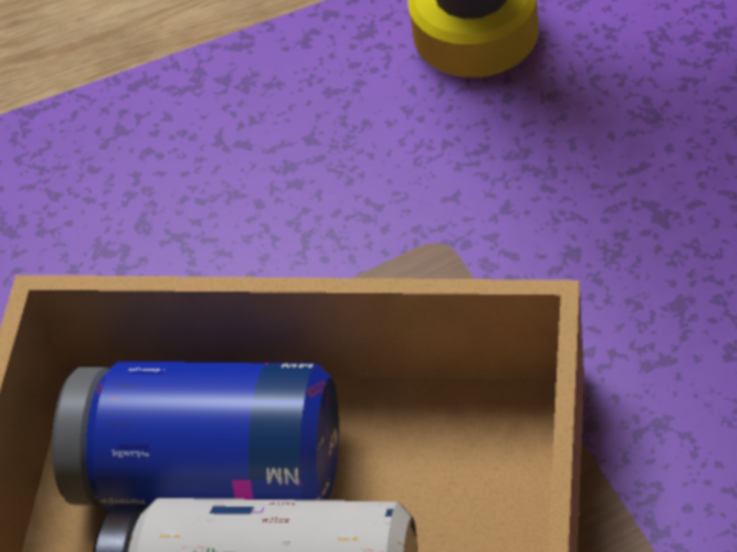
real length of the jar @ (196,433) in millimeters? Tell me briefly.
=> It measures roughly 123 mm.
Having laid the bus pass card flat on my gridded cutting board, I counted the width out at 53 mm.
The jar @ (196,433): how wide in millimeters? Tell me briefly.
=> Probably around 58 mm.
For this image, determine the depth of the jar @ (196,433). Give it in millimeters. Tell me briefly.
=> I'd estimate 765 mm.
